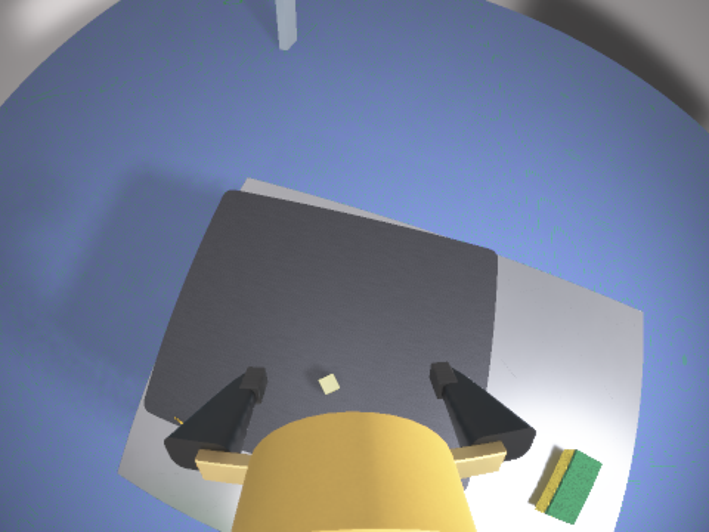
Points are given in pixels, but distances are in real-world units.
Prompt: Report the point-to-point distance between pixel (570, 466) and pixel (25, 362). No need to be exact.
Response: 85 inches.

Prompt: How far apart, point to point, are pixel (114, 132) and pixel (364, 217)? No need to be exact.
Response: 85 inches.

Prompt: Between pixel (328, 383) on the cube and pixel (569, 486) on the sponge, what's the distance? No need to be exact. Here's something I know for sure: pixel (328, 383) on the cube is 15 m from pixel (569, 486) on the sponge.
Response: 15 m can't be right. It looks like about 15 inches.

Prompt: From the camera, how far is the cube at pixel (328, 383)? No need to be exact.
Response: 15 inches.

